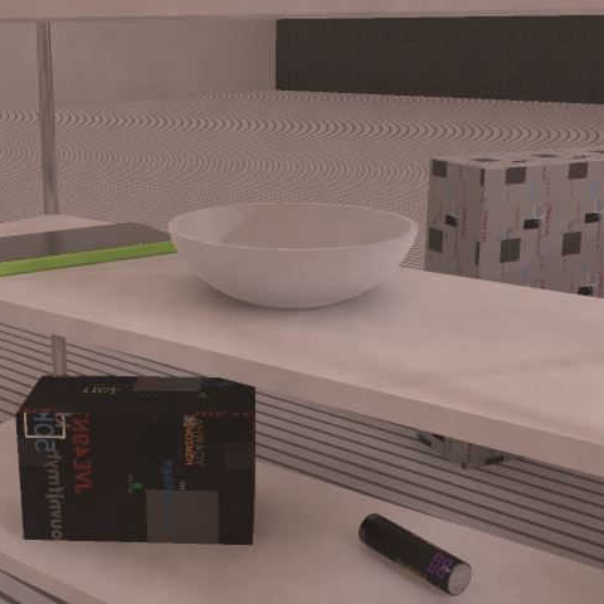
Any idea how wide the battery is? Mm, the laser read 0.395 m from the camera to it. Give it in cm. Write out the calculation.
Distance from the camera ≈ 39.5 cm (given)
Edges: (406, 567), (423, 539)
Size in pixels = sqrt((423 - 406)^2 + (567 - 539)^2) = 33 px
Focal length ≈ 980 px
Actual size = distance from the camera * size in pixels / focal length = 39.5 * 33 / 980 = 1.3 cm
